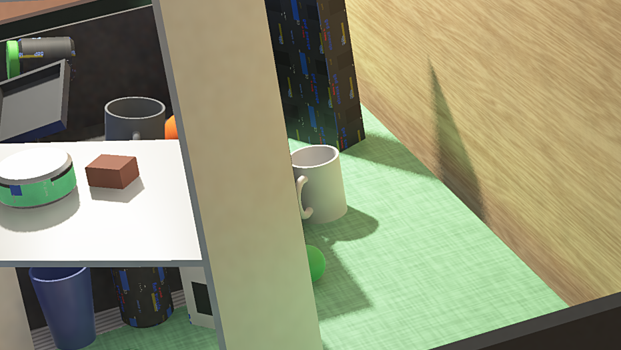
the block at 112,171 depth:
6.6 feet
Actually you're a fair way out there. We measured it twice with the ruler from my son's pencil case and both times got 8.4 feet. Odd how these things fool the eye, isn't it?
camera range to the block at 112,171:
8.4 feet
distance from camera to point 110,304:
10 feet
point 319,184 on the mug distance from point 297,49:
1.1 feet
